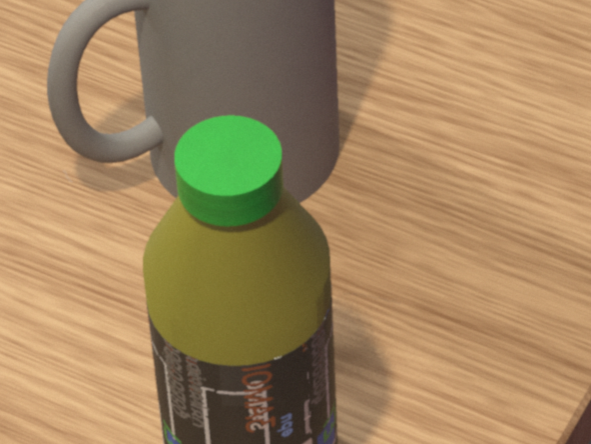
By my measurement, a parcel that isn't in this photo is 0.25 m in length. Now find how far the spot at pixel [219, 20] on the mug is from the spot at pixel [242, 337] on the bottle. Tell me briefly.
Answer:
roughly 0.133 m
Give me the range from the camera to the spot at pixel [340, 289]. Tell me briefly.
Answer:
It's 0.936 m away.
